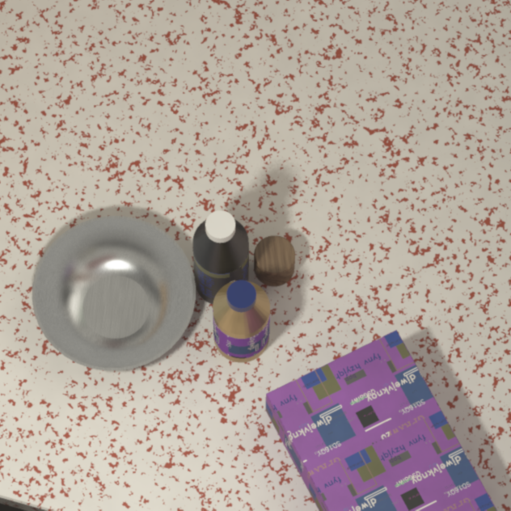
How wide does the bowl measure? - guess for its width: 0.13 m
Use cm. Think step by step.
Distance from the camera ≈ 290.5 cm
Edge pixels: (32, 293), (195, 293)
Size in pixels = 195 − 32 = 163 px
Focal length ≈ 2780 px
Actual size = distance from the camera × size in pixels / focal length = 290.5 × 163 / 2780 = 17.0 cm
